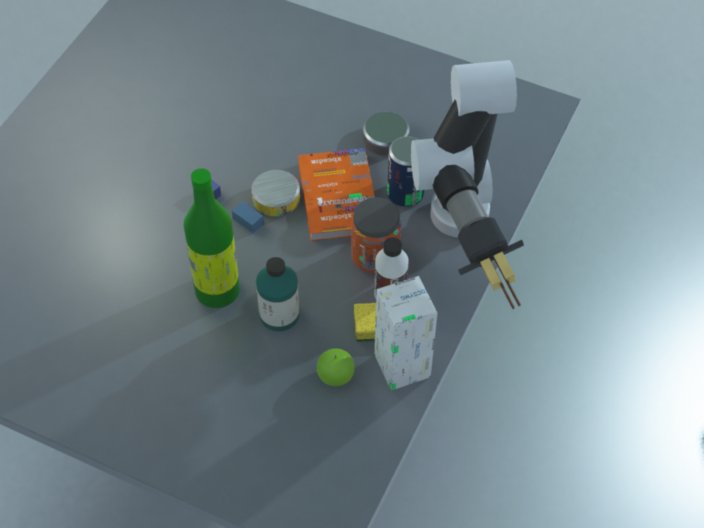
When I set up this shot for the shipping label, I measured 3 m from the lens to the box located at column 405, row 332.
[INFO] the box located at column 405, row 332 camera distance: 3 m.
